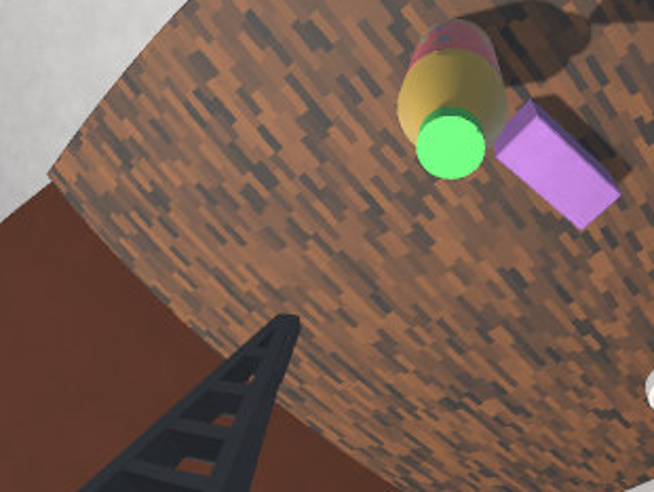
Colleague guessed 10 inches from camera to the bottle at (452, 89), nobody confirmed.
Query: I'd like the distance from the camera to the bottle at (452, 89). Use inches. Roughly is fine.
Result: 9 inches
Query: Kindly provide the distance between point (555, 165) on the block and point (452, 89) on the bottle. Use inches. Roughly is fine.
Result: 6 inches
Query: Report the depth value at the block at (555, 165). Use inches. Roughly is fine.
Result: 13 inches
